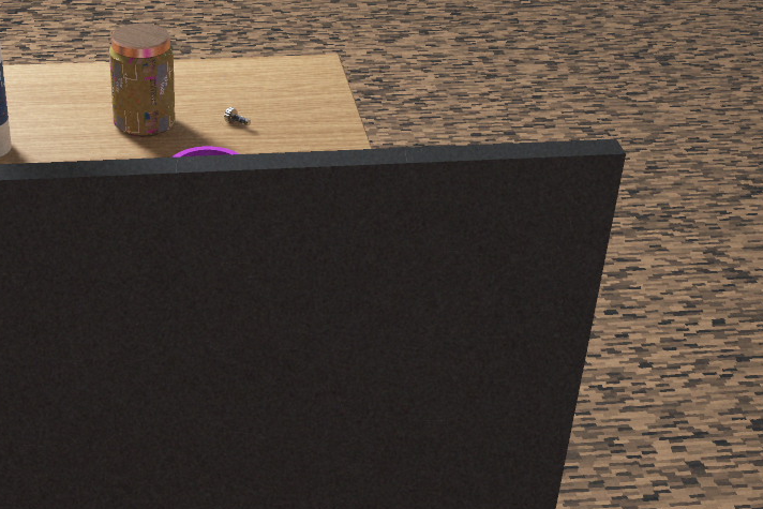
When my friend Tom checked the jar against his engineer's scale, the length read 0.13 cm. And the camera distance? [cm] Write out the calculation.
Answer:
0.13 cm can't be right, so I'll go by the picture.
Physical size ≈ 13.5 cm
Endpoints: (140, 23), (143, 136)
Apparent size = √((143 − 140)² + (136 − 23)²) = 113 px
Focal length ≈ 1390 px
Distance = focal length × physical size / apparent size = 1390 × 13.5 / 113 = 166.1 cm
